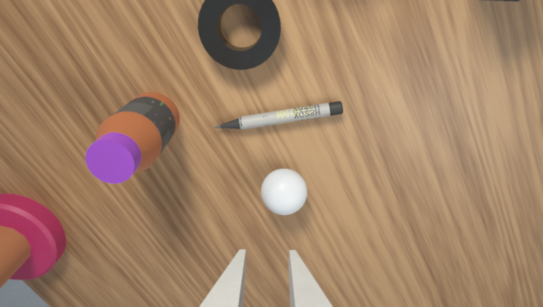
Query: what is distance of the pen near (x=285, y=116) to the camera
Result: about 29.3 centimeters
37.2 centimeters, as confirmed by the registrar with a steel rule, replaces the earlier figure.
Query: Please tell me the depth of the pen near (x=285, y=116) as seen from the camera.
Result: 37.2 centimeters
